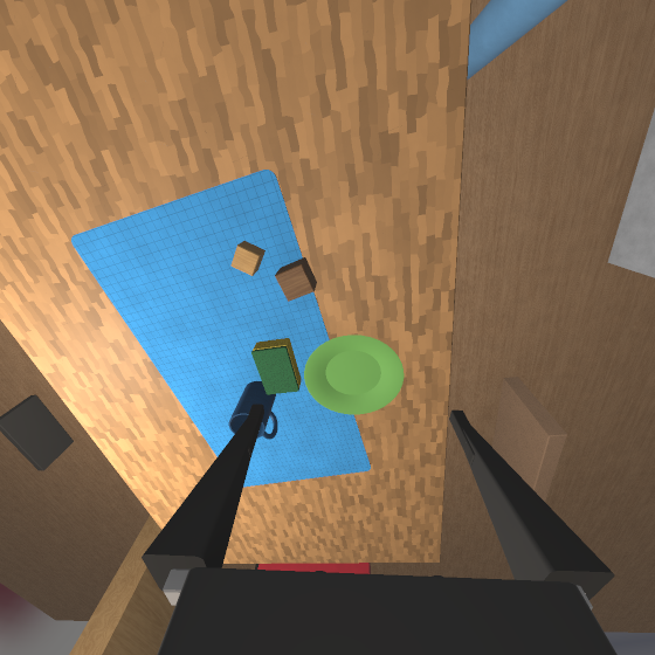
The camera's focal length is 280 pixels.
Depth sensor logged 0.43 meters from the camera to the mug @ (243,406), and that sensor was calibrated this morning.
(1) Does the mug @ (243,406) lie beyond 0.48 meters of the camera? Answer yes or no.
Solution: no
